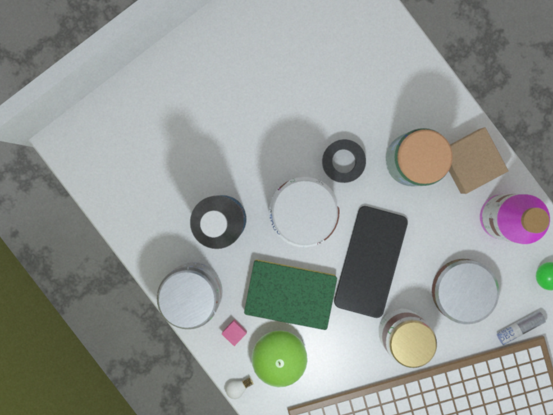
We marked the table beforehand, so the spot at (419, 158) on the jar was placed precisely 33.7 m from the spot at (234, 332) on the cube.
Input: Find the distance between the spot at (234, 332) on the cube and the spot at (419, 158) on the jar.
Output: It looks closer to 33.7 cm, so I'd double-check that 33.7 m.
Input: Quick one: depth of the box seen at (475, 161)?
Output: 123.3 cm
